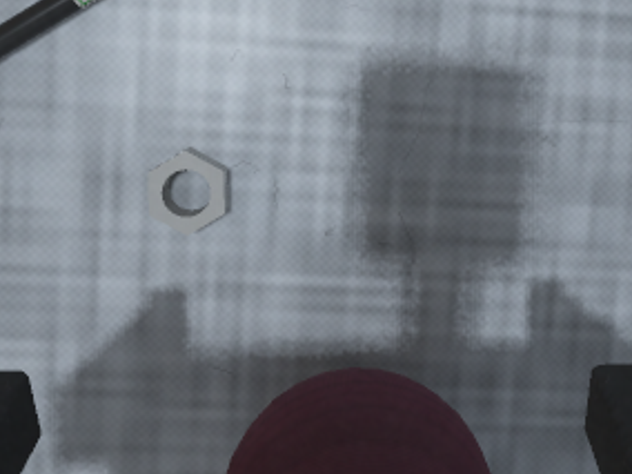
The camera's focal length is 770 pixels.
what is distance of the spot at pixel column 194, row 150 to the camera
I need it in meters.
About 0.209 m.
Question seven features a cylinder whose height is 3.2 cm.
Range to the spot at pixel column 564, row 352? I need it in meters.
Around 0.226 m.
